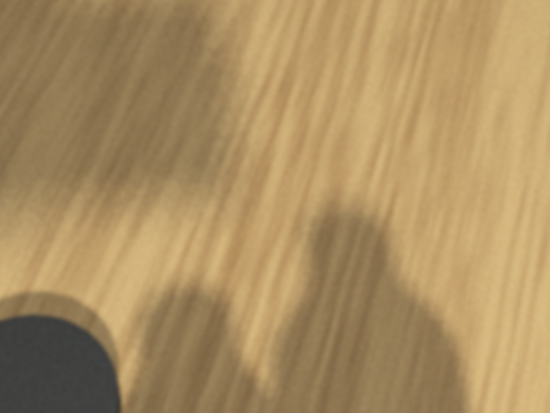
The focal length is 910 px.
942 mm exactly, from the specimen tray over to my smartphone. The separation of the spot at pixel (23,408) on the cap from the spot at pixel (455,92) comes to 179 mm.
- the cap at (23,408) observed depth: 249 mm
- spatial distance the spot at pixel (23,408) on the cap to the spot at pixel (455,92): 179 mm
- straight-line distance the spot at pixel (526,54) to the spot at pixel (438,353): 127 mm
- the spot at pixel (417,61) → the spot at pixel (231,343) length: 128 mm
